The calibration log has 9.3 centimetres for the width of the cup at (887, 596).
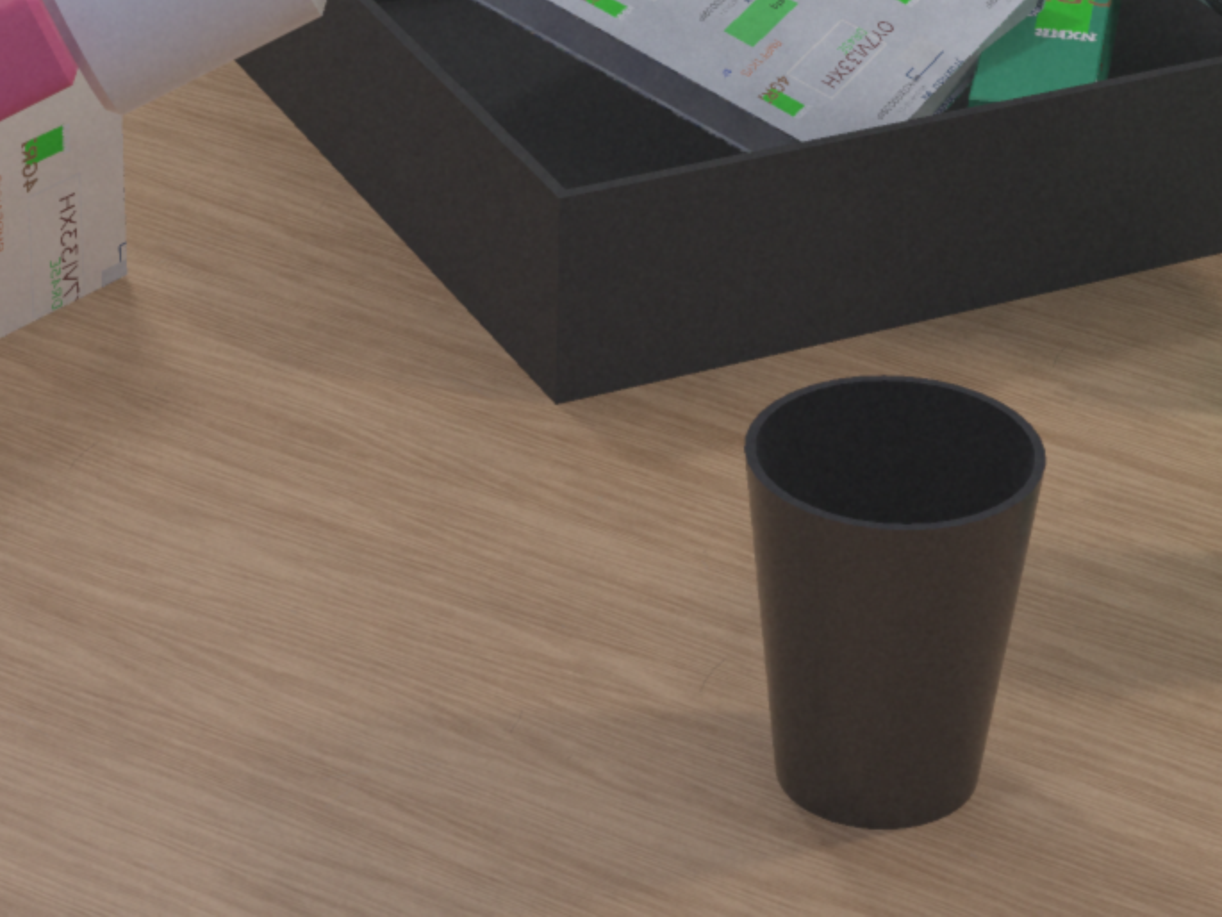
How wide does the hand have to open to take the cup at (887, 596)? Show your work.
Actual size = 9.3 cm, as given
So the width is 9.3 cm.
